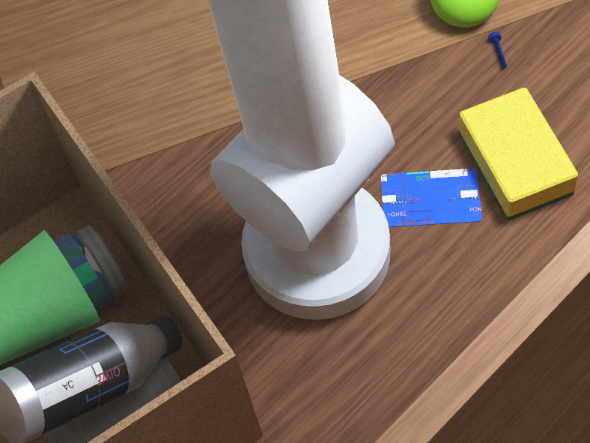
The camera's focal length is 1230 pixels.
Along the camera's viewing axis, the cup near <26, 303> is 35.7 in out.
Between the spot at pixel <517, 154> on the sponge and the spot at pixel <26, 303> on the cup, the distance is 17.2 in.
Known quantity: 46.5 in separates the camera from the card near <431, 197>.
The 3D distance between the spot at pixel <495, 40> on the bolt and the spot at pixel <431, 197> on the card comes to 7.6 in.
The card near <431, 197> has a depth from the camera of 46.5 in.
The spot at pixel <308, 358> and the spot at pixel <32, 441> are 10.1 in apart.
